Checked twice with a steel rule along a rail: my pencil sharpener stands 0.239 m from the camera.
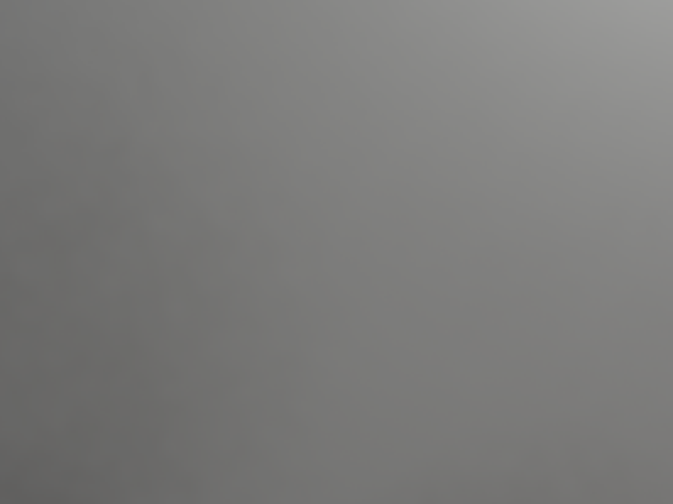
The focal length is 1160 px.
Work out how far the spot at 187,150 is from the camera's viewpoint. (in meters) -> 0.204 m
